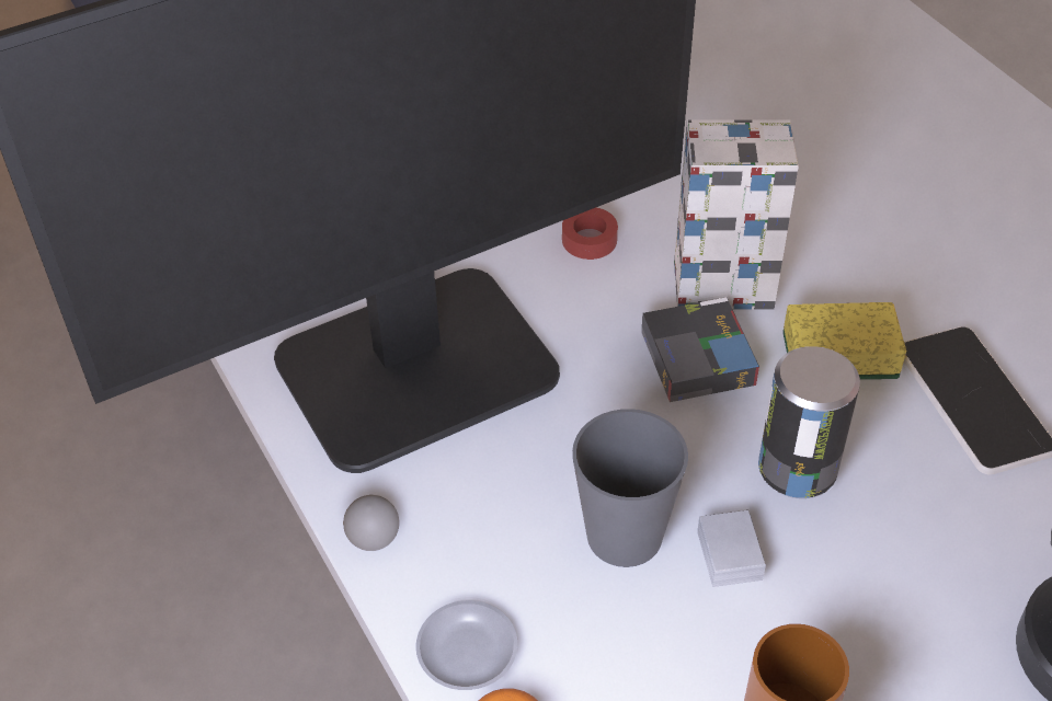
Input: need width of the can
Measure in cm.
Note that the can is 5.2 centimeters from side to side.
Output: 5.2 centimeters.
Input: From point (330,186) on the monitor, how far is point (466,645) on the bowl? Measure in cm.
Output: 29.8 centimeters.
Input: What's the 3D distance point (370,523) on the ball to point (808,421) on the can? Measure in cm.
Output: 28.6 centimeters.
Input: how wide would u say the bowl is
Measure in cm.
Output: 6.2 centimeters.
